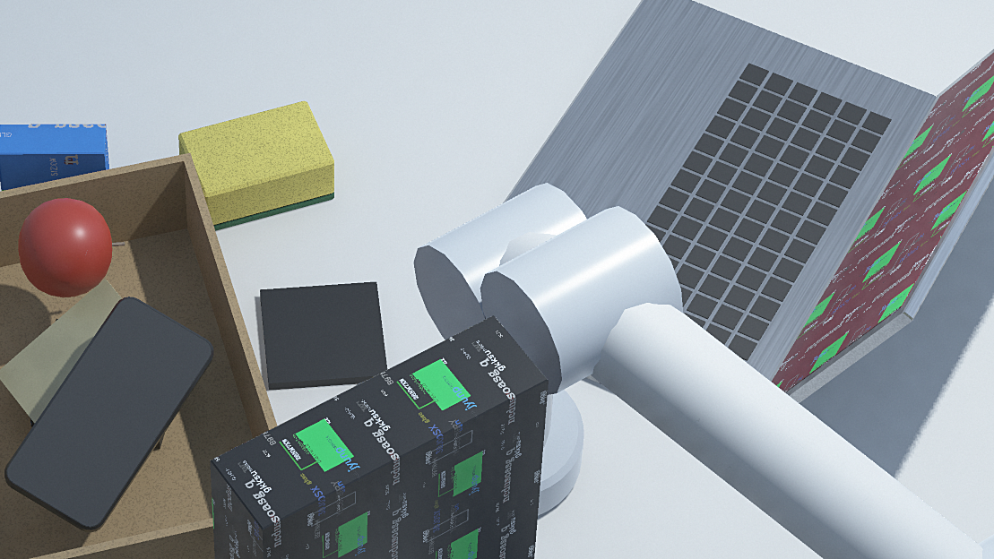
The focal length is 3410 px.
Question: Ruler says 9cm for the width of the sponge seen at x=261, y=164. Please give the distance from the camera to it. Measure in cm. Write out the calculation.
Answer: Physical span = 9.0 cm (your figure)
Edge pixels: (199, 181), (327, 147)
Span in pixels = √((327 − 199)² + (181 − 147)²) = 132 px
Distance from the camera = focal length × physical span ÷ span in pixels = 3410 × 9.0 ÷ 132 = 232.5 cm
